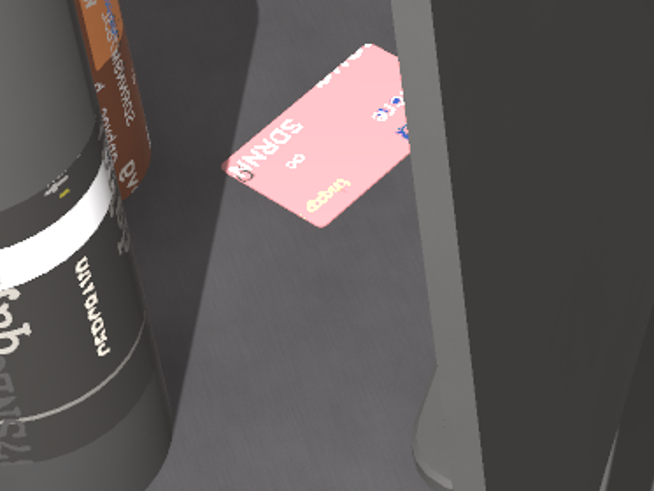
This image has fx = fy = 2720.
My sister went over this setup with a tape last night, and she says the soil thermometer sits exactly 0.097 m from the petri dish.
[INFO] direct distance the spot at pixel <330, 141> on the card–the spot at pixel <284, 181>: 0.026 m
